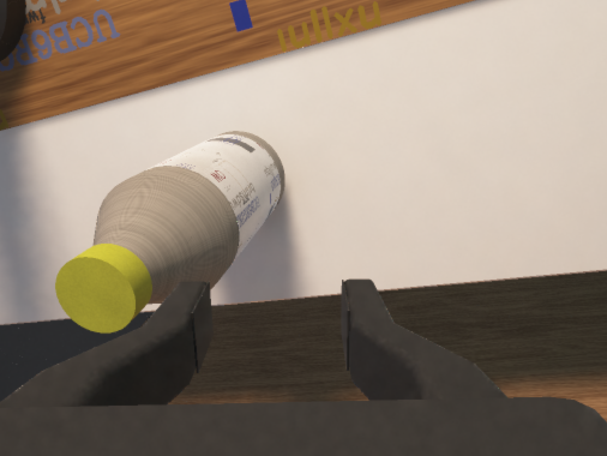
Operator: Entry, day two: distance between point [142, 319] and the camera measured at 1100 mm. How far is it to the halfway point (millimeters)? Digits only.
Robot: 550
